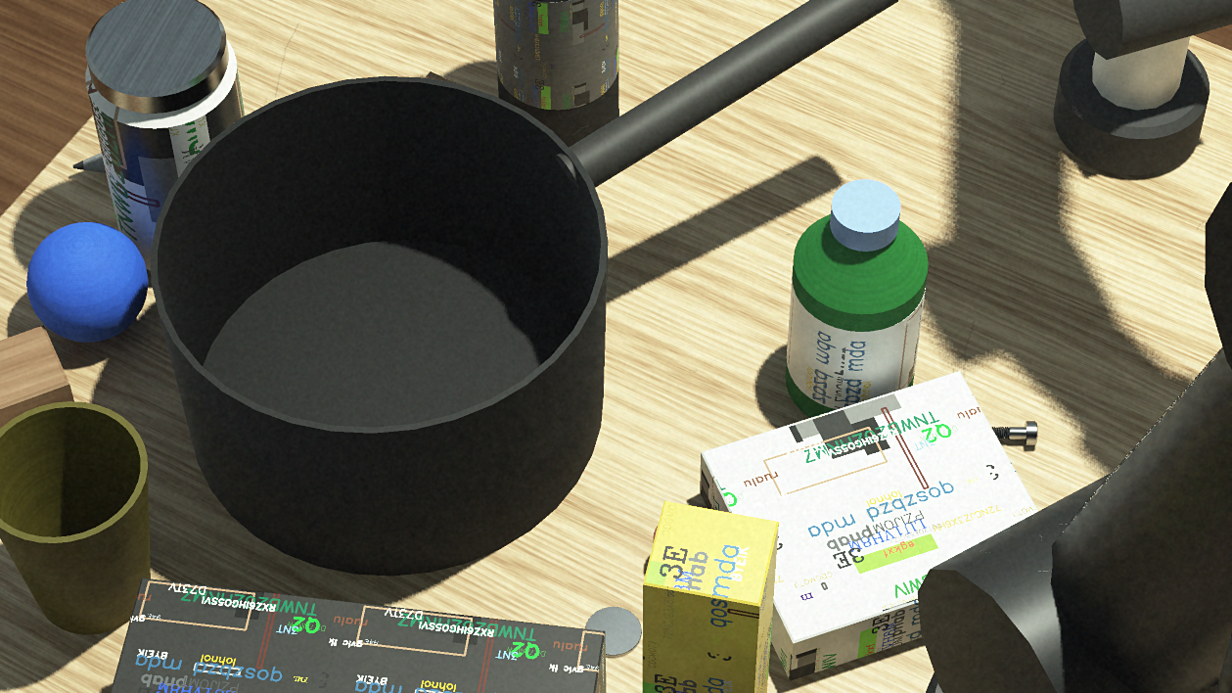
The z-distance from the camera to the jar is 131 centimetres.
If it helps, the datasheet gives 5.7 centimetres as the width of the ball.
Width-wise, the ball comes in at 5.7 centimetres.
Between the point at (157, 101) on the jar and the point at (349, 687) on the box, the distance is 29.6 centimetres.
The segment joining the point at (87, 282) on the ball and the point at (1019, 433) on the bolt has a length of 44.2 centimetres.
